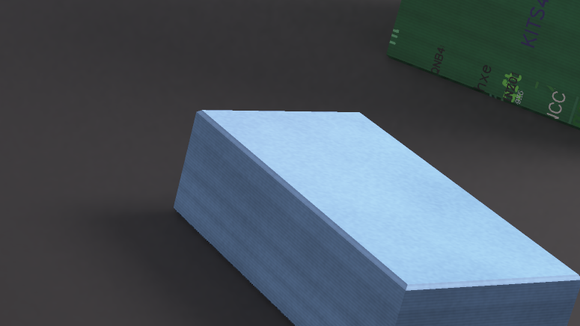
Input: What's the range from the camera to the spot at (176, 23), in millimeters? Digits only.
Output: 384
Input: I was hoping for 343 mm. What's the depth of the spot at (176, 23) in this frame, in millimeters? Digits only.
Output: 384
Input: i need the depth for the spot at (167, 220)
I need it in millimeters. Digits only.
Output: 282
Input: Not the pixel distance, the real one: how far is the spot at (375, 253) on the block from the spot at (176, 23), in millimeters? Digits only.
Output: 153
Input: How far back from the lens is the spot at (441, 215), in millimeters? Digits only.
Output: 262
